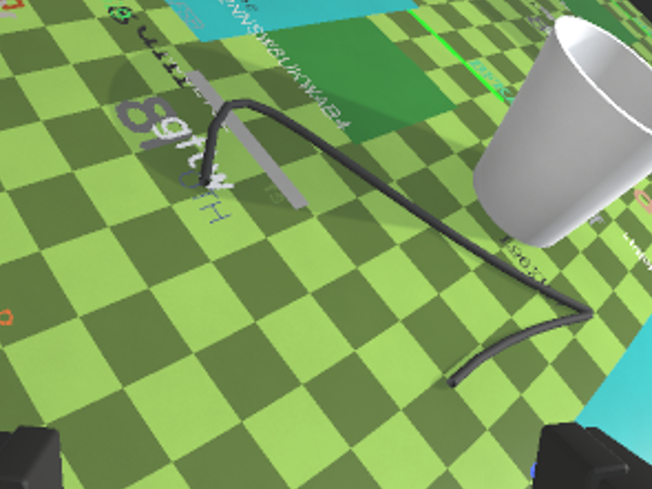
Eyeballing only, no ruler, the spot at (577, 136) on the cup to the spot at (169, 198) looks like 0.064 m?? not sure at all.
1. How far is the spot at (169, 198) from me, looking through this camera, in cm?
21.9
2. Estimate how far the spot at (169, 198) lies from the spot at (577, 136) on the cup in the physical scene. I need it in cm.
14.9
